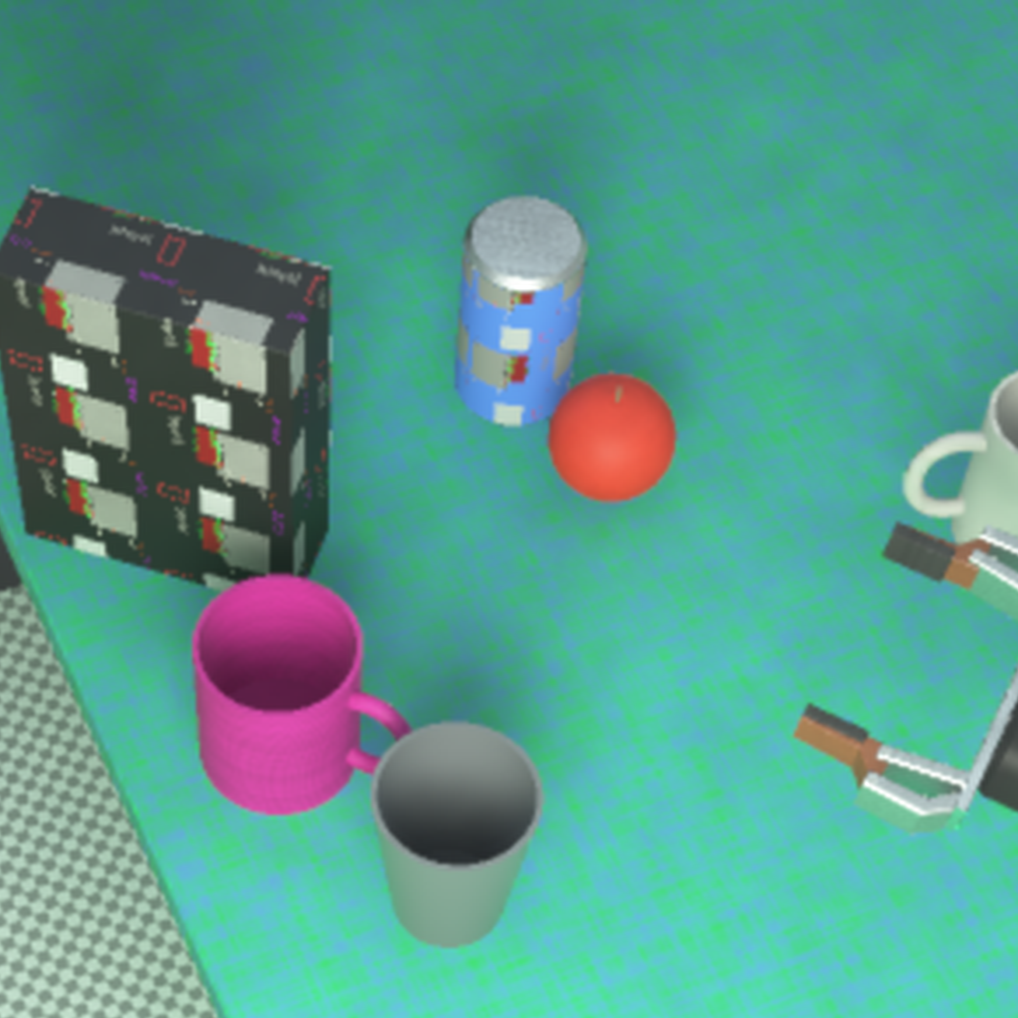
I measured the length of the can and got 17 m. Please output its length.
It looks closer to 0.13 m, so I'd double-check that 17 m.
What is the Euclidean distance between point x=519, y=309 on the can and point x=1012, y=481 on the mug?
0.28 m.
